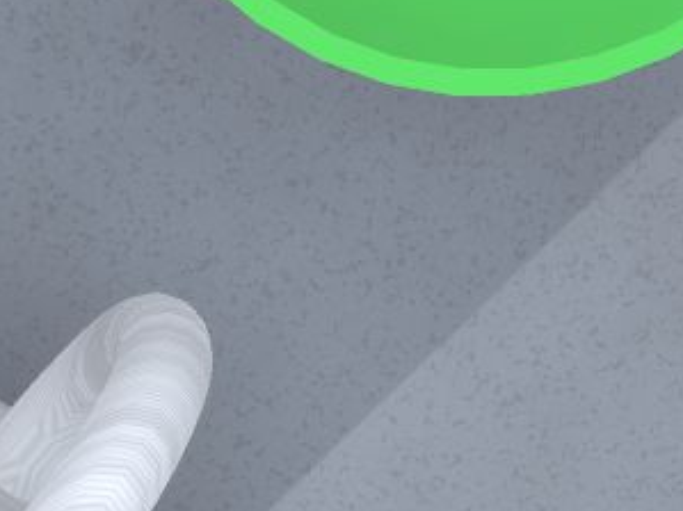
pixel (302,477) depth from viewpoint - 202 mm
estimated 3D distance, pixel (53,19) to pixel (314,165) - 38 mm
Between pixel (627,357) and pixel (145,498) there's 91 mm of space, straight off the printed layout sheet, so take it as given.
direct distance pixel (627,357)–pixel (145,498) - 91 mm
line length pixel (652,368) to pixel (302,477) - 51 mm
